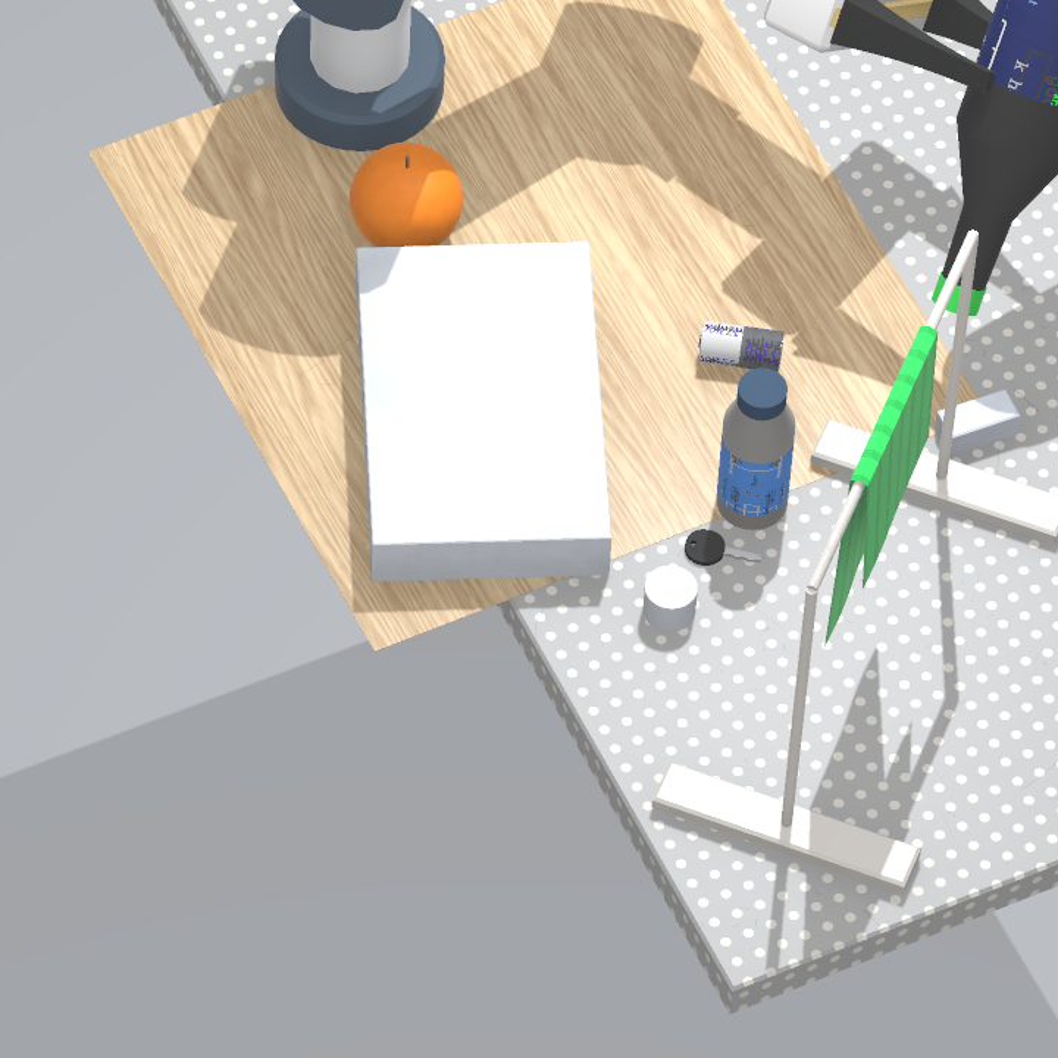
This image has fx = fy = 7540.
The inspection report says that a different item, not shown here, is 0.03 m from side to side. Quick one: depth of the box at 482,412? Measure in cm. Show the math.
Actual span ≈ 14.6 cm
Opposite edges: (364, 417), (600, 405)
Span in the image = √((600 − 364)² + (417 − 405)²) = 236 px
Distance from the camera = focal length × actual span / span in the image = 7540 × 14.6 / 236 = 466.5 cm
